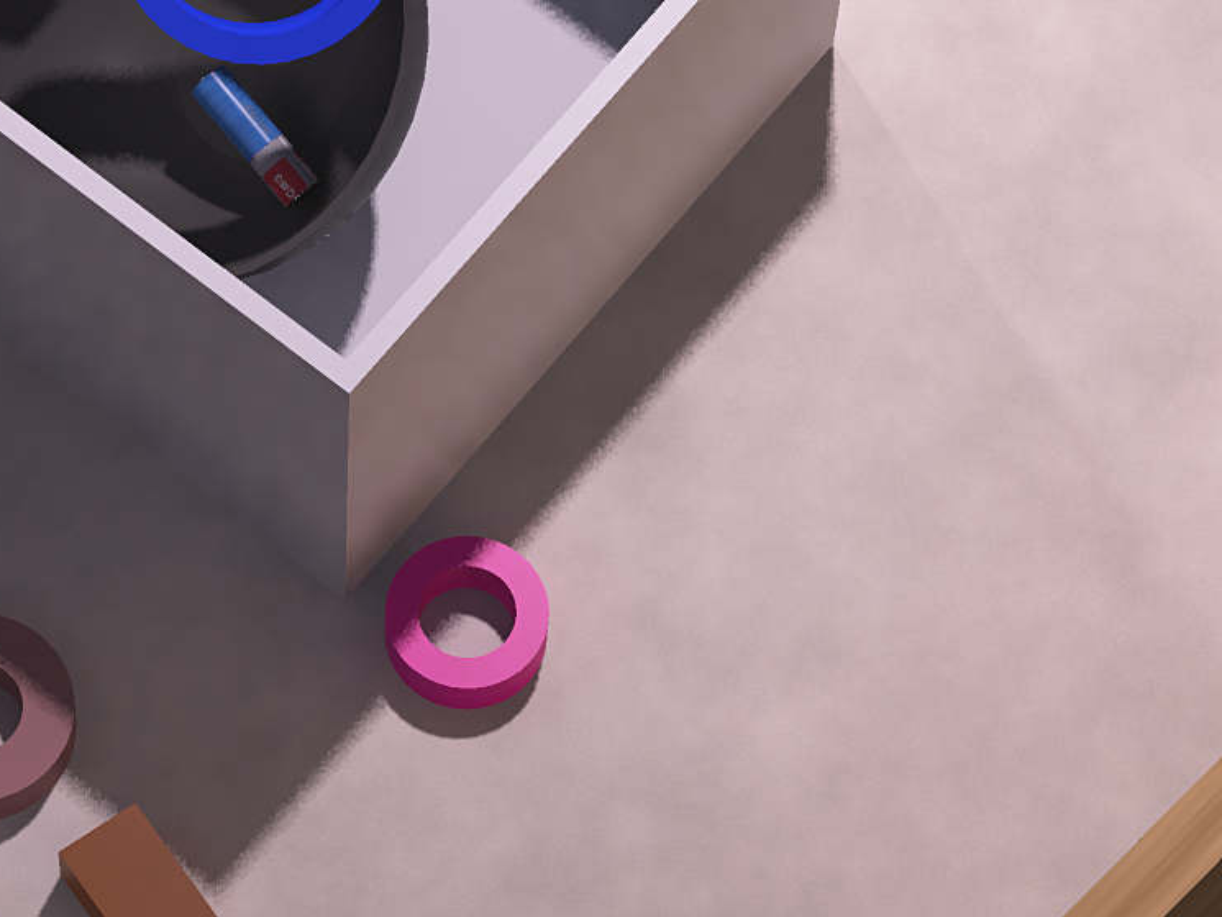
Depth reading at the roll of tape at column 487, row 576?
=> around 2.36 m
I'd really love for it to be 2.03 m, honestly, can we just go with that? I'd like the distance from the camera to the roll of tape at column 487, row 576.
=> around 2.36 m
